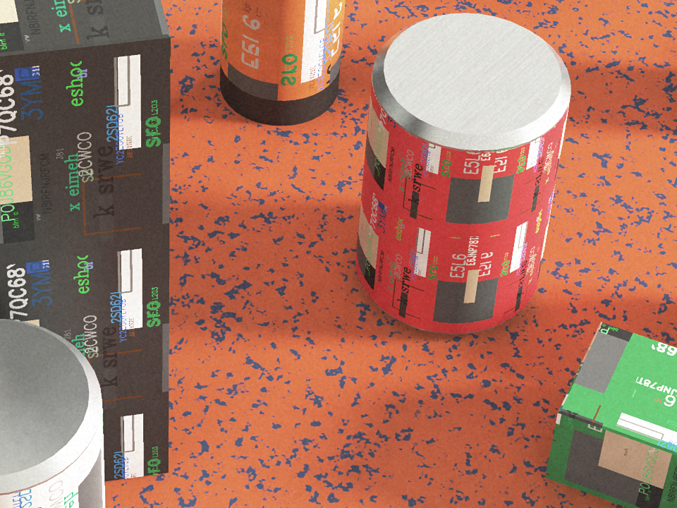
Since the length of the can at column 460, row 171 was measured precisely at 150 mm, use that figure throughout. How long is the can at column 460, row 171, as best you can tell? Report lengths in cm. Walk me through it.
Physical size = 15.0 cm (as stated)
No estimate is needed, so the answer is 15.0 cm.
